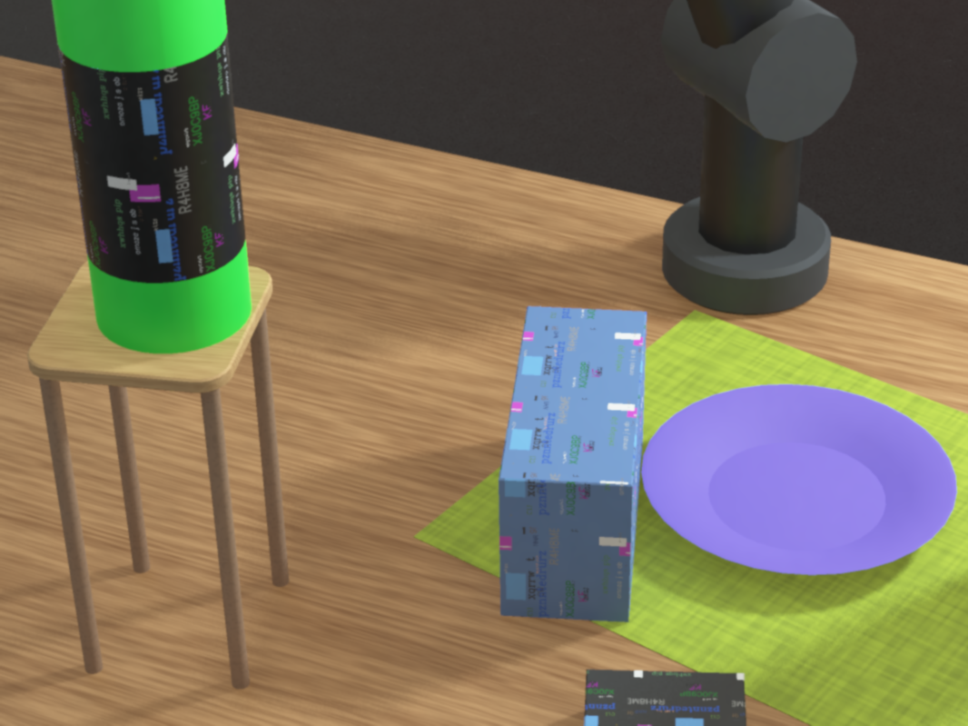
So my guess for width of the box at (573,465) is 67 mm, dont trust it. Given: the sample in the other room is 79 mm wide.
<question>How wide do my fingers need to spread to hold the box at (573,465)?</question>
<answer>73 mm</answer>
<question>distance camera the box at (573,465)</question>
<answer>1151 mm</answer>
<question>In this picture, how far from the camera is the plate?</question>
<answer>1292 mm</answer>
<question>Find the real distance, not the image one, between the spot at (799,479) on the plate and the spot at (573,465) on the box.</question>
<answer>195 mm</answer>
